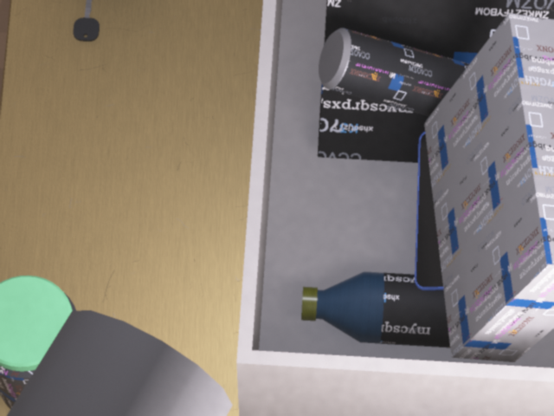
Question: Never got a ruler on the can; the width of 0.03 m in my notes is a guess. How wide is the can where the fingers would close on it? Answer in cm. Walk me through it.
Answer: Distance from the camera ≈ 136.0 cm
Endpoints: (382, 103), (398, 44)
Size in the image = sqrt((398 - 382)^2 + (103 - 44)^2) = 61 px
Focal length ≈ 1600 px
Physical size = distance from the camera * size in the image / focal length = 136.0 * 61 / 1600 = 5.2 cm
